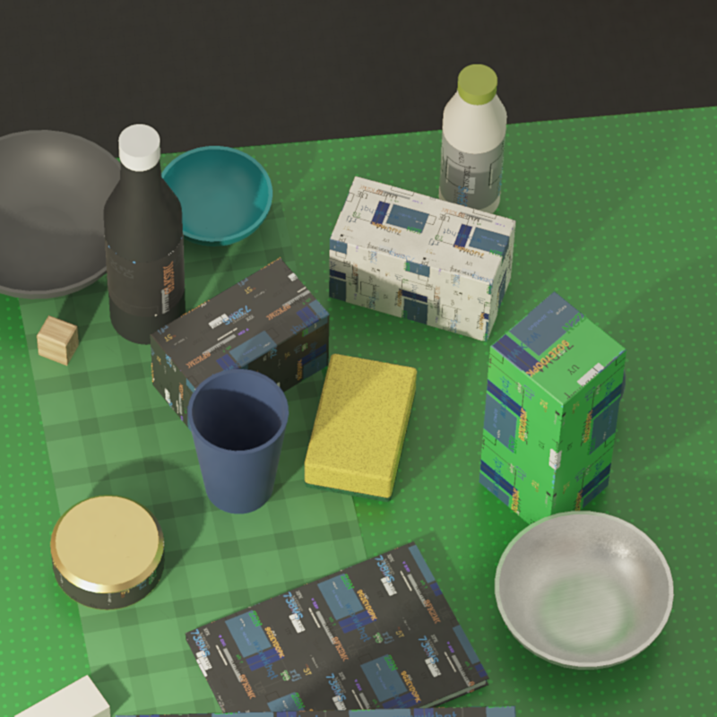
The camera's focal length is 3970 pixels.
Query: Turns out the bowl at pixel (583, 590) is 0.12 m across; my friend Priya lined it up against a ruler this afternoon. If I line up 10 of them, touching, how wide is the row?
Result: 1.2 m
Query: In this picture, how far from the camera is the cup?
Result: 2.86 m
